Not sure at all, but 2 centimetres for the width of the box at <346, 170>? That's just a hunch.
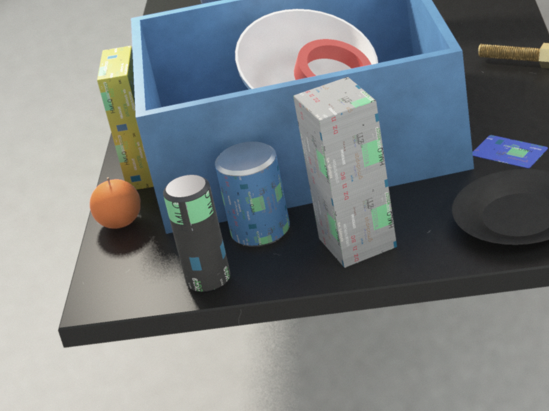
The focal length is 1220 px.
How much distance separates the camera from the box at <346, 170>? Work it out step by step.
Real span ~ 9.4 cm
Endpoints: (308, 179), (385, 165)
Apparent span = sqrt((385 - 308)**2 + (179 - 165)**2) = 78 px
Depth = focal length * real span / apparent span = 1220 * 9.4 / 78 = 147.0 cm
